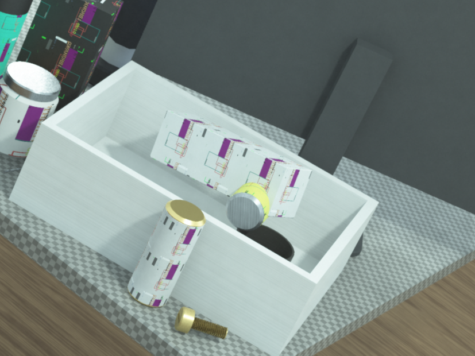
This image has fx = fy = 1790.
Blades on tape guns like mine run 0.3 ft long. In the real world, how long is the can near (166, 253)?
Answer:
Roughly 0.5 ft.
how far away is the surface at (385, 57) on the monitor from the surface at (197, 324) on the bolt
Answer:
Roughly 1.7 ft.
